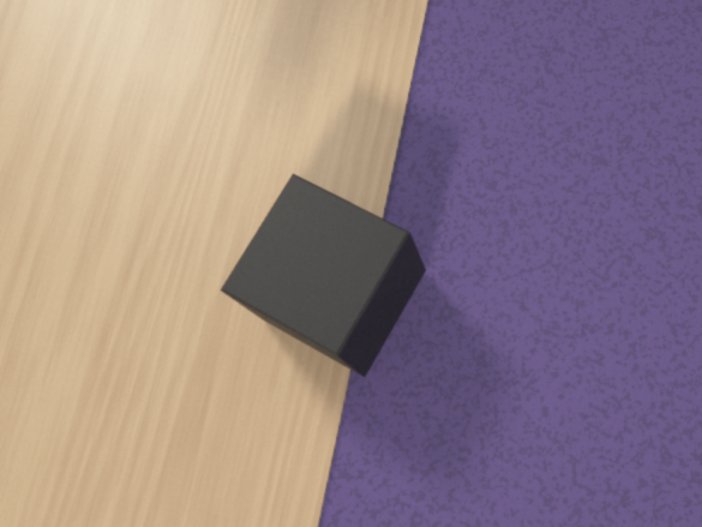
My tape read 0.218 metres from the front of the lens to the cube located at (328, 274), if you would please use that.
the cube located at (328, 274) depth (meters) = 0.218
